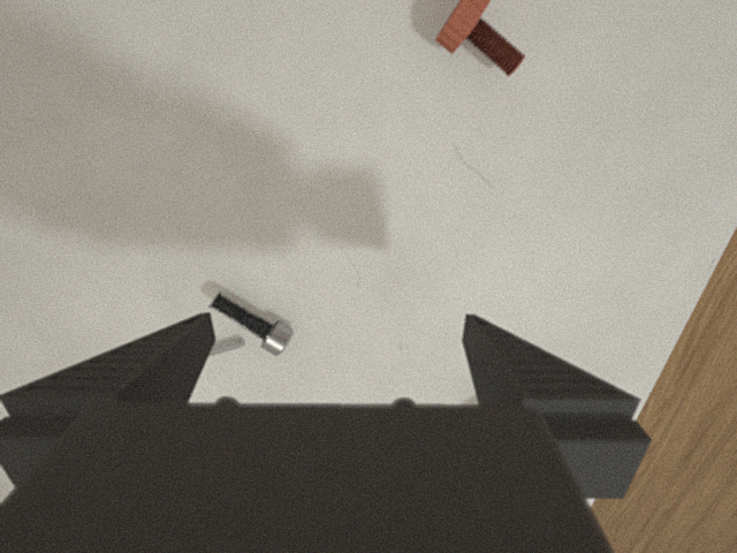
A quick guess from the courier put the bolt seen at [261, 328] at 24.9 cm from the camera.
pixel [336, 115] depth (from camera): 14.5 cm
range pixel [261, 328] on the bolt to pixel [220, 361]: 4.3 cm
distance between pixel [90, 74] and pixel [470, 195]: 15.4 cm
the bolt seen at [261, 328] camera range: 17.8 cm
